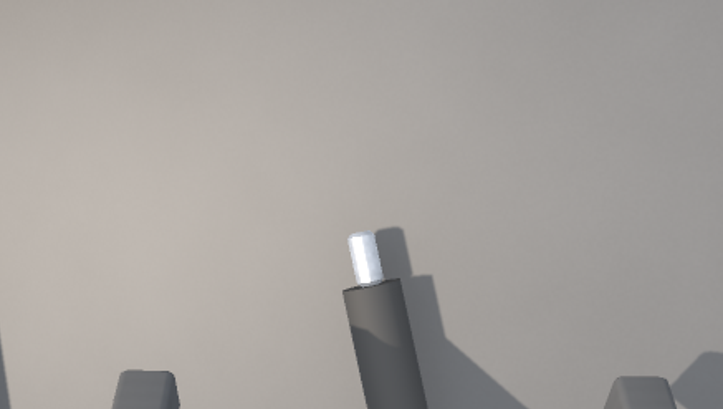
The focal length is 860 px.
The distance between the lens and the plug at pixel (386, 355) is 169 millimeters.
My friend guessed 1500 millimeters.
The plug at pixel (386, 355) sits 169 millimeters from the camera.
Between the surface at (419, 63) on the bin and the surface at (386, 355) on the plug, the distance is 59 millimeters.
